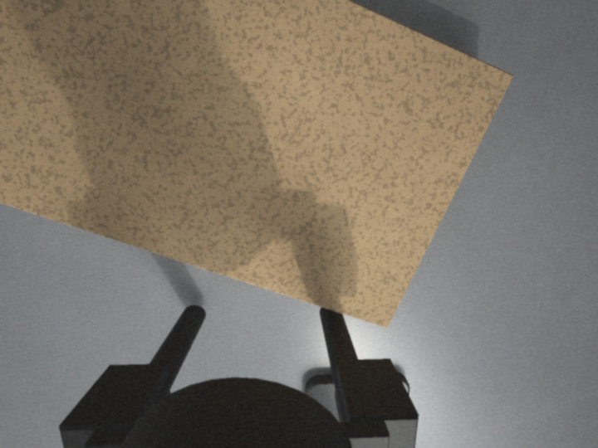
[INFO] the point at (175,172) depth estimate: 14 centimetres
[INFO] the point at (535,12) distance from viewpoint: 15.4 centimetres
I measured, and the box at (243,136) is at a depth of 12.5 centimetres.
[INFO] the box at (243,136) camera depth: 12.5 centimetres
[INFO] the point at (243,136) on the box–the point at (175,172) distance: 3.3 centimetres
